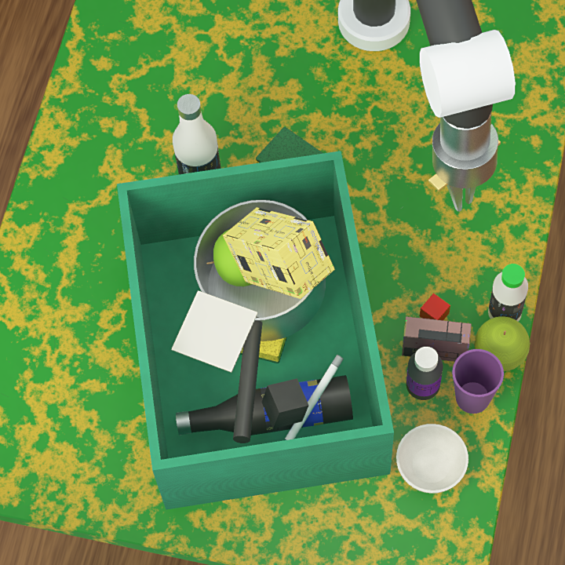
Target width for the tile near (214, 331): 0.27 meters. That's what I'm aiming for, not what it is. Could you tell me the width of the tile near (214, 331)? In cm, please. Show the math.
Distance ≈ 214.0 cm
Edges: (185, 318), (243, 343)
Size in the image = sqrt((243 - 185)^2 + (343 - 318)^2) = 63 px
Focal length ≈ 1650 px
True size = distance * size in the image / focal length = 214.0 * 63 / 1650 = 8.2 cm
